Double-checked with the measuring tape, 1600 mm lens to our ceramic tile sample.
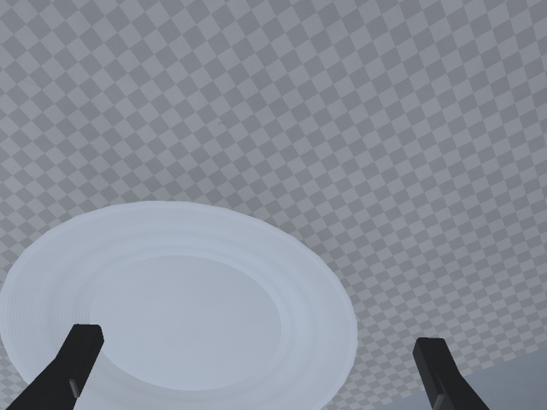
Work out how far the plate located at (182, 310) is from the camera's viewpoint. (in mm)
273 mm.
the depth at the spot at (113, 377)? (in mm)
301 mm.
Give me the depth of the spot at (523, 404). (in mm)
1818 mm.
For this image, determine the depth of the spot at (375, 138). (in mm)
219 mm.
